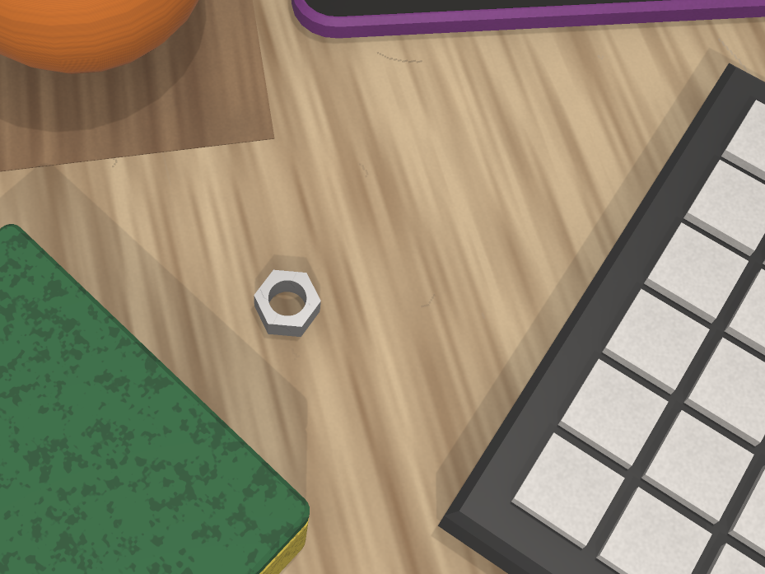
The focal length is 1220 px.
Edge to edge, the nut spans 1.4 centimeters.
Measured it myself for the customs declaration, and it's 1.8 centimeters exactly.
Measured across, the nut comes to 1.8 centimeters.
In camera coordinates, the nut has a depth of 34.3 centimeters.
